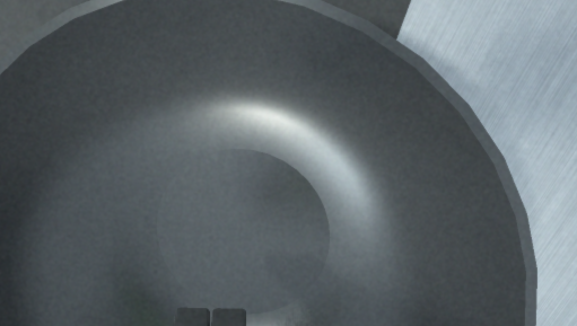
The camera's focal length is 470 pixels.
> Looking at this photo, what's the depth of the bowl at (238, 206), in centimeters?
About 20.9 cm
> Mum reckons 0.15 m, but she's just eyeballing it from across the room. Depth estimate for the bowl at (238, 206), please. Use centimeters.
About 20.9 cm
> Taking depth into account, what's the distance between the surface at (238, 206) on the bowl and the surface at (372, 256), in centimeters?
About 6.2 cm
